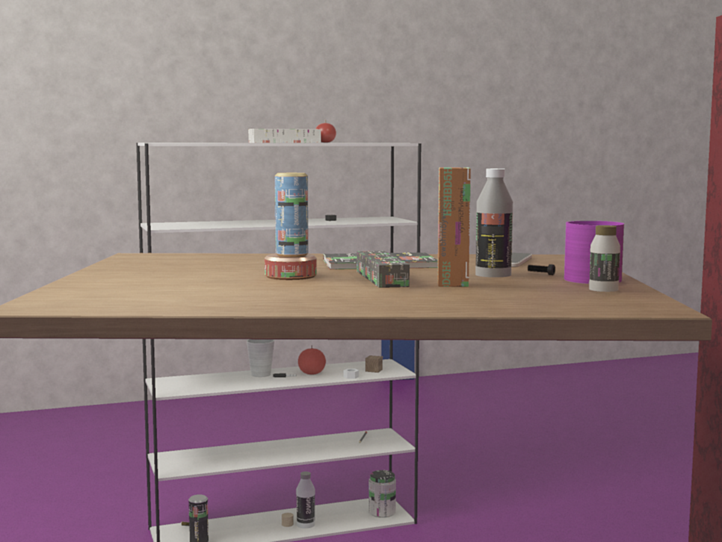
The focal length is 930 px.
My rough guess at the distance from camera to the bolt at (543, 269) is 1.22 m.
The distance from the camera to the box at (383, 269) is 1.41 m.
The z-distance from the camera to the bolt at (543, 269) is 1.55 m.
